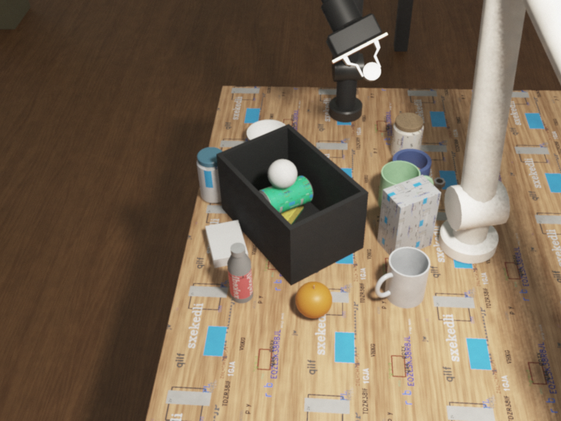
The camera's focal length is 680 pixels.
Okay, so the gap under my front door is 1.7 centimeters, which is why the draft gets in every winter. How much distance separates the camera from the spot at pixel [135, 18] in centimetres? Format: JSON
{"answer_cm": 370.5}
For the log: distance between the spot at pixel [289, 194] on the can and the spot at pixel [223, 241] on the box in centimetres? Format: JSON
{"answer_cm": 18.4}
